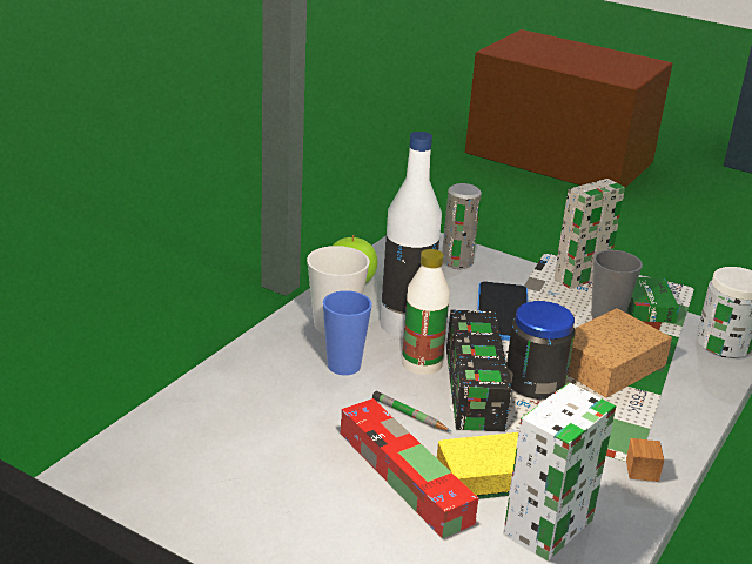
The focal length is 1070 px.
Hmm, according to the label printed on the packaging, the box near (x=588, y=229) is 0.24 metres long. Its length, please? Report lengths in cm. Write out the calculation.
Actual size = 24.0 cm, as given
No estimate is needed, so the answer is 24.0 cm.
